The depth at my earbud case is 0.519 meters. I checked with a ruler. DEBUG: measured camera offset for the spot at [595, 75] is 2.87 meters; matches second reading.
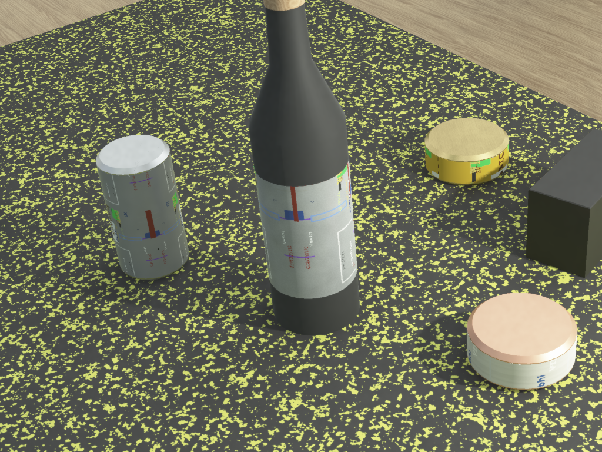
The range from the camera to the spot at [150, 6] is 1.61 meters.
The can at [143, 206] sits 0.978 meters from the camera.
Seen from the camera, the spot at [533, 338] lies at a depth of 0.855 meters.
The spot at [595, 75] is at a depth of 2.87 meters.
